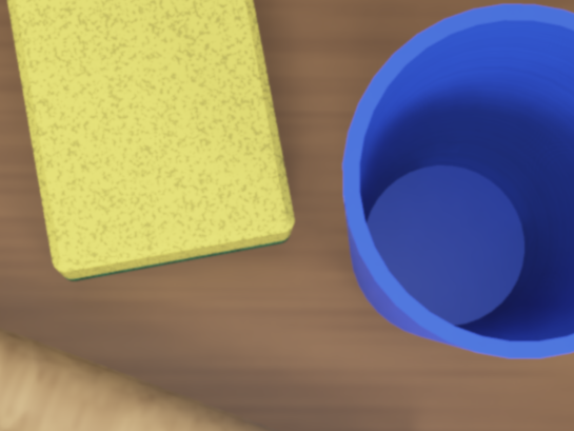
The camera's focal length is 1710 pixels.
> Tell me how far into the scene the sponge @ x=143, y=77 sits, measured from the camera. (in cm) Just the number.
39.6
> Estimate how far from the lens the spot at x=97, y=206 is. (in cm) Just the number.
39.2
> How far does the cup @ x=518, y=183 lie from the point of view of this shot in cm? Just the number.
40.6
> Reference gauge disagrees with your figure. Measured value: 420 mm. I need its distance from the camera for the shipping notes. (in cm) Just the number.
42
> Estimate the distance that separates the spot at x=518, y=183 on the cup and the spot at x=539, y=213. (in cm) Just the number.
1
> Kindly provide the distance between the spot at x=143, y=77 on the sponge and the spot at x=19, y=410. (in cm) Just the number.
8.4
